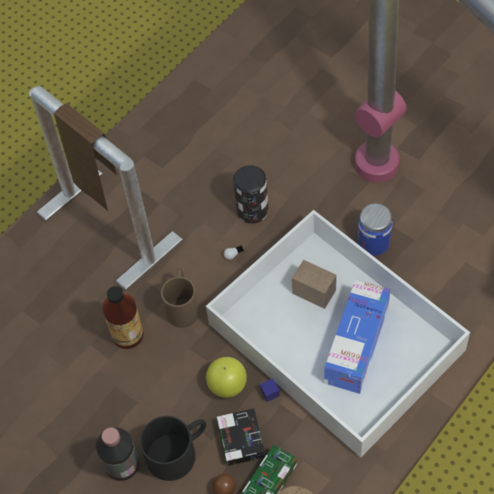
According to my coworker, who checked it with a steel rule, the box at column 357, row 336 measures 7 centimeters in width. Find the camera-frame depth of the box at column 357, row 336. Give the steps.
Actual size = 7.0 cm (given)
Edges: (337, 329), (376, 342)
Size in pixels = √((376 - 337)² + (342 - 329)²) = 41 px
Focal length ≈ 1150 px
Depth = focal length · actual size / size in pixels = 1150 · 7.0 / 41 = 196.3 cm
